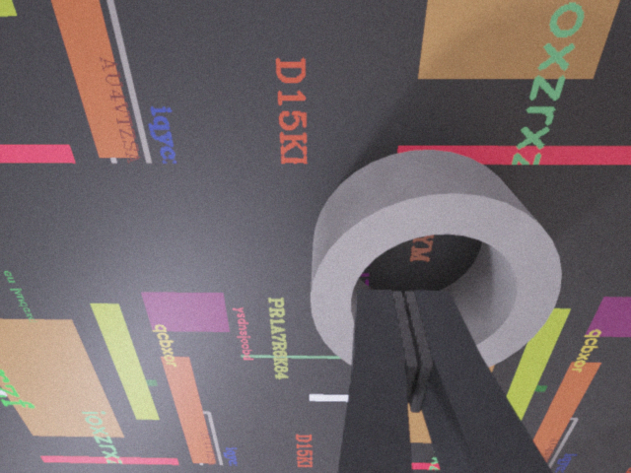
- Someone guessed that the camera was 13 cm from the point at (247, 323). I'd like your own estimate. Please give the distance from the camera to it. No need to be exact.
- 27 cm, roughly.
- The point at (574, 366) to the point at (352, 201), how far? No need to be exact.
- Just about 22 cm.
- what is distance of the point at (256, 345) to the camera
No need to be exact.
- The camera is 28 cm from the point at (256, 345).
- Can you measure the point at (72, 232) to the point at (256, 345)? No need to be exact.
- The distance is about 13 cm.
